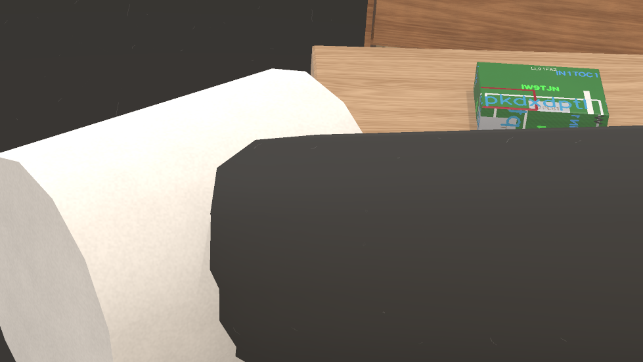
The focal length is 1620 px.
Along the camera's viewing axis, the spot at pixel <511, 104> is 120.8 centimetres out.
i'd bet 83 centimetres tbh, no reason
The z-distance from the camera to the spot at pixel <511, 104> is 120.8 centimetres.
